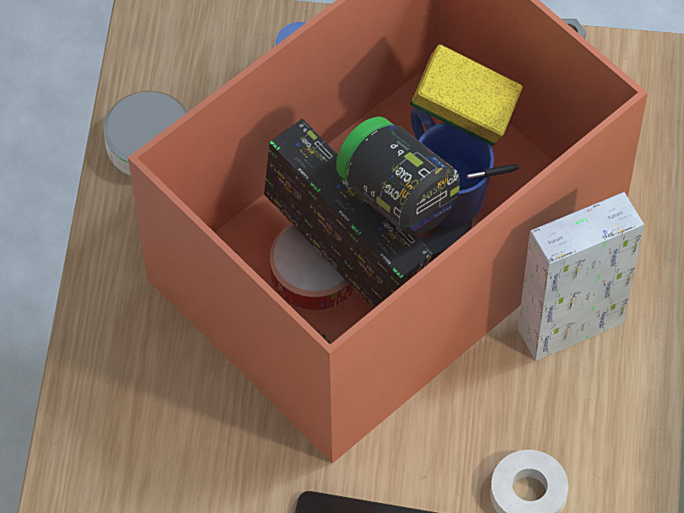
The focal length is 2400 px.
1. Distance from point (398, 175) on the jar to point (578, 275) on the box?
0.19 meters.
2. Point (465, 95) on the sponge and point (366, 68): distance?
0.14 meters.
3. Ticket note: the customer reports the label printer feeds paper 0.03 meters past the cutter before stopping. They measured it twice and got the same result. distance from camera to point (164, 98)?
2.33 meters.
